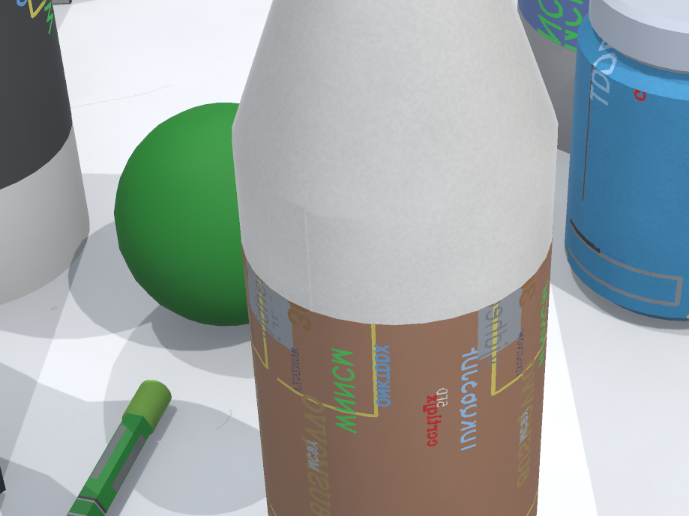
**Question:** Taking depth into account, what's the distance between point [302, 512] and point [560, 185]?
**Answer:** Around 8.7 inches.

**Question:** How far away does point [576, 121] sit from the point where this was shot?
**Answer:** Around 17 inches.

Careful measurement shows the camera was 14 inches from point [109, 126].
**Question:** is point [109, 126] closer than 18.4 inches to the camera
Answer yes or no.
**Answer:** Yes.

